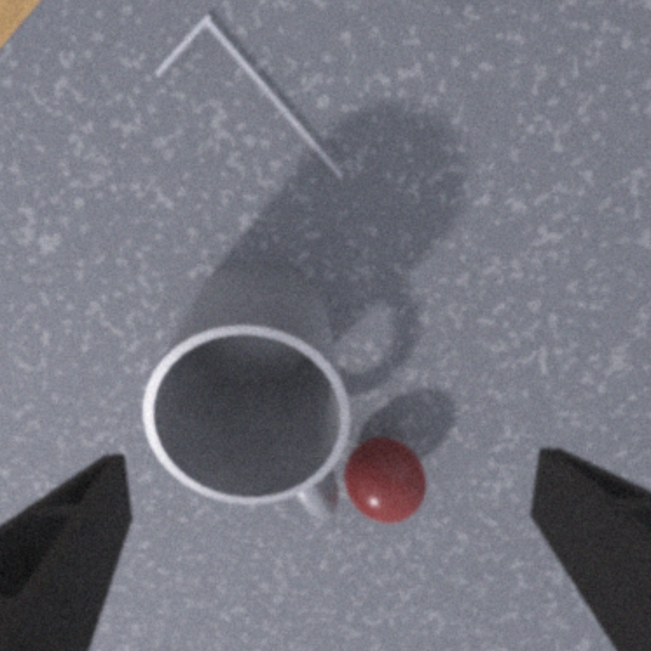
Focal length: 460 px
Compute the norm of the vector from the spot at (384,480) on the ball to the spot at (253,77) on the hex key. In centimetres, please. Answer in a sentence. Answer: I'd say 18.8 centimeters.
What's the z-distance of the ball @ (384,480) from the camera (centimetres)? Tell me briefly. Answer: Depth: 22.7 centimeters.
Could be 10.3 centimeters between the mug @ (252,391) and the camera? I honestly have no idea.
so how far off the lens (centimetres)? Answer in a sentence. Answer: The depth is 23.3 centimeters.
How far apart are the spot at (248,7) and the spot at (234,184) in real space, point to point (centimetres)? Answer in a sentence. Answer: It comes to 7.1 centimeters.
